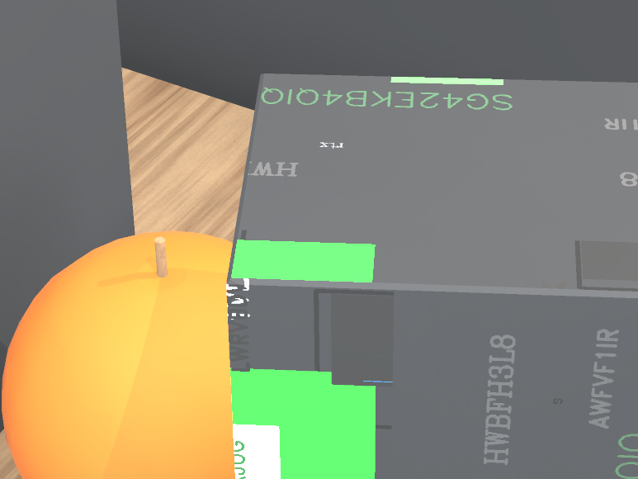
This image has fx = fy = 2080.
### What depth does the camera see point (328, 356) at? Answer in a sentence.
It's about 14in away.

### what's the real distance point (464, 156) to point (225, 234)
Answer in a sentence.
The distance is about 10.2in.

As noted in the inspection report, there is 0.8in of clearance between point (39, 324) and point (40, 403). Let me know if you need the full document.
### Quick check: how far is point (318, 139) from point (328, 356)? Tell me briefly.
Straight line: 1.8in.

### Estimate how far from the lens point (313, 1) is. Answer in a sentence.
That's 26.4in.

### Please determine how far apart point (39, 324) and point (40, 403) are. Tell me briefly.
Straight line: 0.8in.

